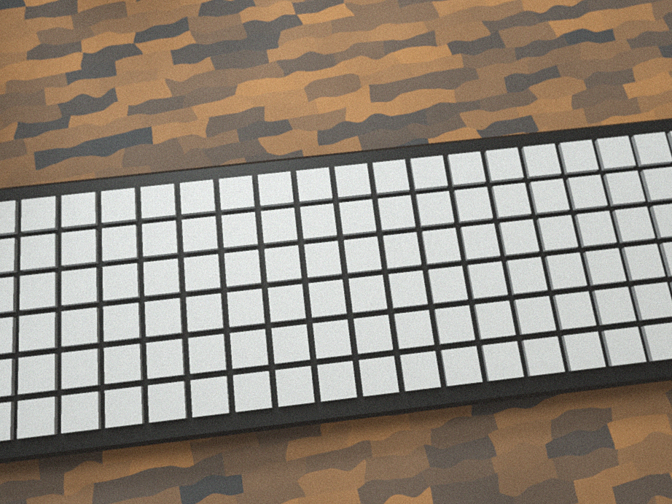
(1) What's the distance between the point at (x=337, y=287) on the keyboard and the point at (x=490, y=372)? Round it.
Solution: 0.08 m
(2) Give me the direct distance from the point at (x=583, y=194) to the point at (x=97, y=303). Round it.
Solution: 0.24 m
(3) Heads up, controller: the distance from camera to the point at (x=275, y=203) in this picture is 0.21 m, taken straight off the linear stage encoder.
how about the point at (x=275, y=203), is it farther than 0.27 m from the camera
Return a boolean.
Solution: false
